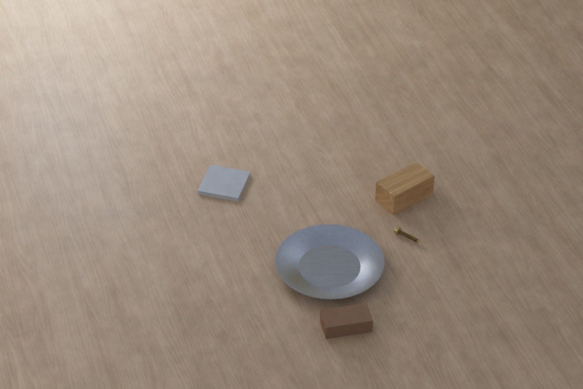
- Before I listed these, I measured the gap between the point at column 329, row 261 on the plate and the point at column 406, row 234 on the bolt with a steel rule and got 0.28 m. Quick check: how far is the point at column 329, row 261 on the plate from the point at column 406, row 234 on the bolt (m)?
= 0.28
